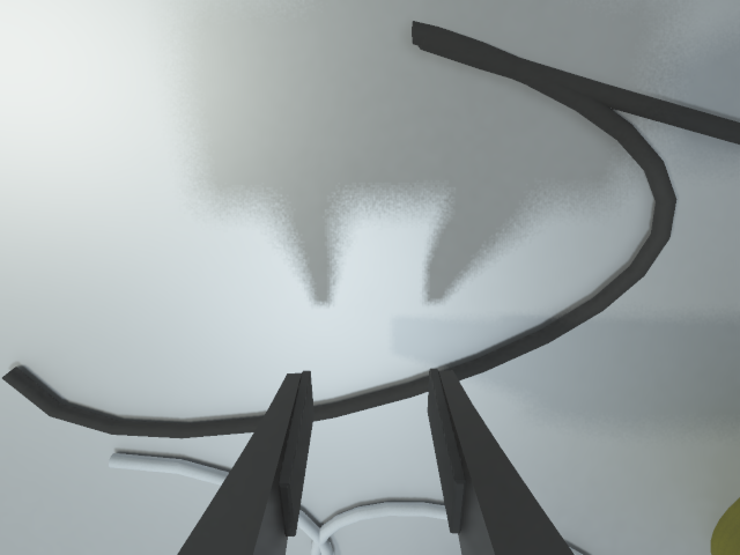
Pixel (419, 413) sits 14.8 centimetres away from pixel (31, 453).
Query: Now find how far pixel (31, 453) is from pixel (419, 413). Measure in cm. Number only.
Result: 14.8
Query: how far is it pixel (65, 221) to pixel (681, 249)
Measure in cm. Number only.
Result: 18.7
